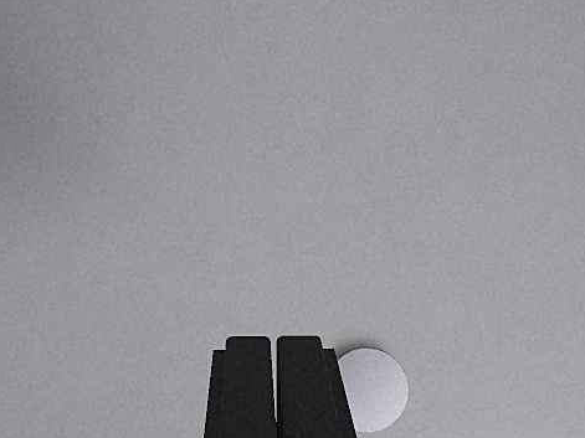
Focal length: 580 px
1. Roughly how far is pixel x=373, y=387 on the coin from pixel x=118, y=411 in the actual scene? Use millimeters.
About 67 mm
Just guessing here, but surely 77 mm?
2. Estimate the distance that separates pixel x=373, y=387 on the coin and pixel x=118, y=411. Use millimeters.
About 67 mm
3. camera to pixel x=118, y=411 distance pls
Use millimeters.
About 149 mm
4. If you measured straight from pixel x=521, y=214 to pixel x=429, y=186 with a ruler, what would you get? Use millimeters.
About 26 mm
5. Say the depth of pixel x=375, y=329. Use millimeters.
About 157 mm
